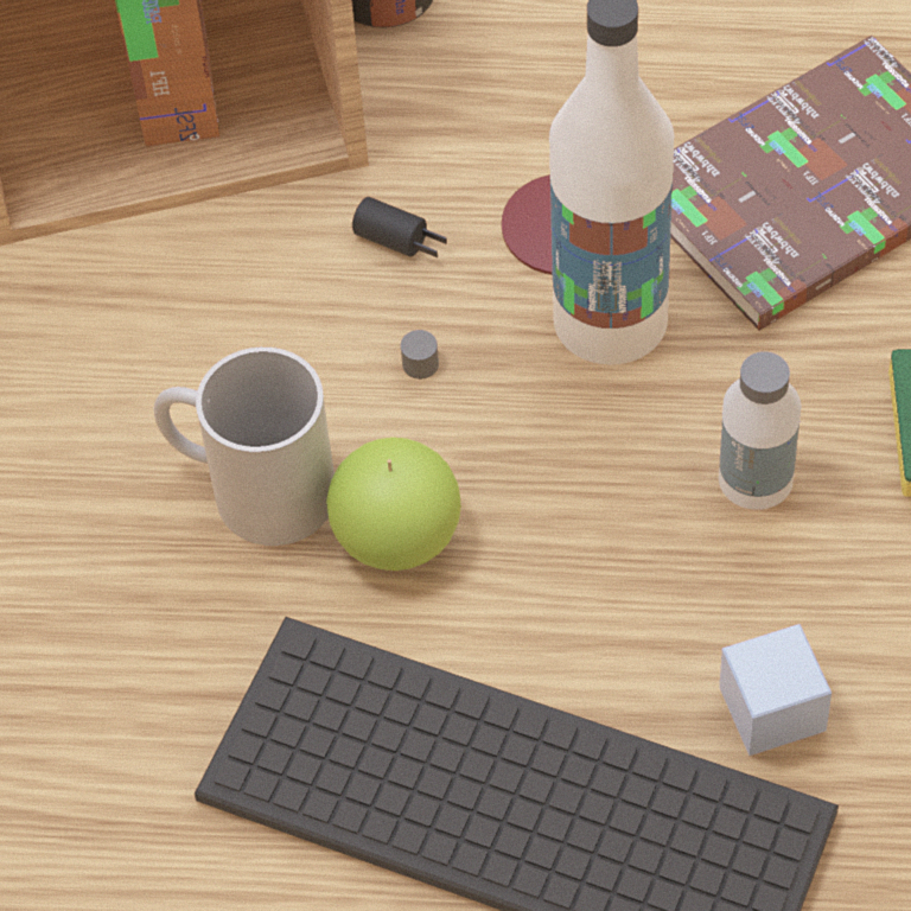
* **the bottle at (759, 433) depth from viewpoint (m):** 1.71
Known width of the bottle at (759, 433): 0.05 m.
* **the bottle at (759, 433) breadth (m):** 0.05
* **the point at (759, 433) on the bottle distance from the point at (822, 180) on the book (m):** 0.28
